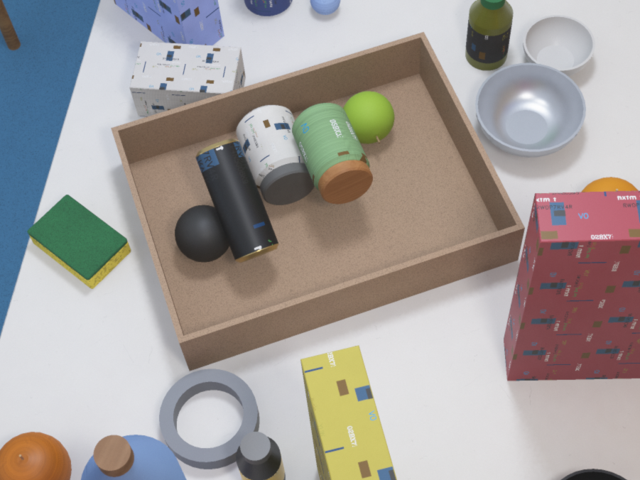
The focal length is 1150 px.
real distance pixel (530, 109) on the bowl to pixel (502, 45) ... 87 millimeters
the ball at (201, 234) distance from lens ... 1304 millimeters
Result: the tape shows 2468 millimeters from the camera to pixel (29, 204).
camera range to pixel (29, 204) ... 2468 millimeters
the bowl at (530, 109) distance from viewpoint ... 1559 millimeters
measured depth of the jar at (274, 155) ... 1450 millimeters
